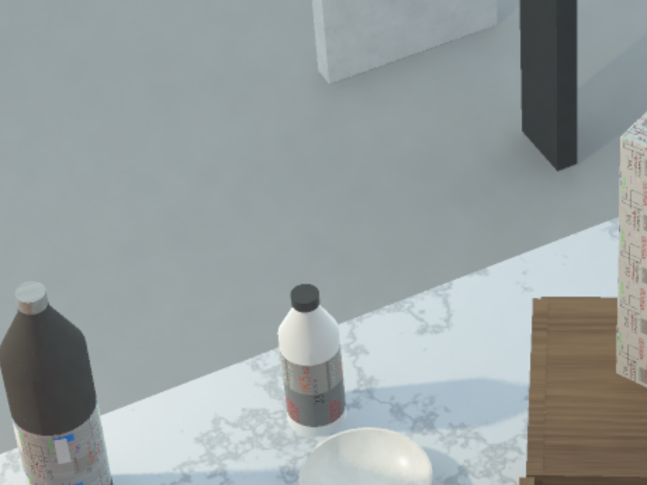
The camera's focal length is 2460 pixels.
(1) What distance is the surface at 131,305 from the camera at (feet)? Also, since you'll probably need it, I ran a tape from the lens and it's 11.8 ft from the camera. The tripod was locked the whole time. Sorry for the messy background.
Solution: The stated value is 11.8 ft.
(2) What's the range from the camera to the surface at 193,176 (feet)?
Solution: That's 12.5 ft.
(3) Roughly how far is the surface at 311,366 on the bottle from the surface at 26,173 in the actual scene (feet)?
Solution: 5.5 ft
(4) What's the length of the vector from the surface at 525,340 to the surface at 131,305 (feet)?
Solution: I get 4.3 ft.
